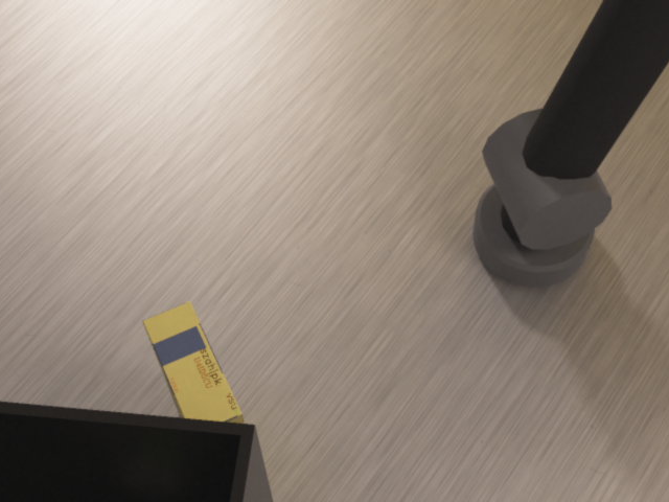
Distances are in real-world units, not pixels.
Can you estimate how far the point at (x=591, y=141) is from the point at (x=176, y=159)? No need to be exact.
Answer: around 43 centimetres
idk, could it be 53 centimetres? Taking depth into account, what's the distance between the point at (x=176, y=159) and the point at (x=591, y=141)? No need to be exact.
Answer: around 43 centimetres
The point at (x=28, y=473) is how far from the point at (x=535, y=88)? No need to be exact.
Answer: around 63 centimetres
